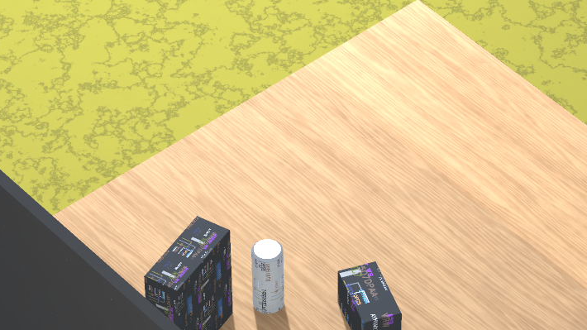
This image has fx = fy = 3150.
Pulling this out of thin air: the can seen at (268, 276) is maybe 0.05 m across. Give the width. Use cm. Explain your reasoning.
Distance: about 524.7 cm
Endpoints: (252, 276), (283, 275)
Size in the image = sqrt((283 - 252)^2 + (276 - 275)^2) = 31 px
Real size = distance * size in the image / focal length = 524.7 * 31 / 3150 = 5.2 cm
